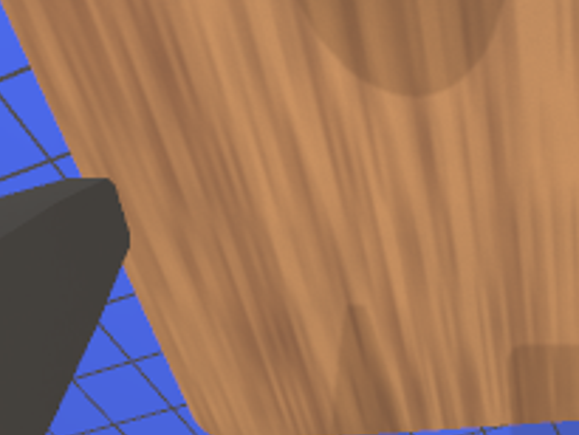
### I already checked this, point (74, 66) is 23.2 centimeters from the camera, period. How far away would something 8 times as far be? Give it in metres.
1.856 m.

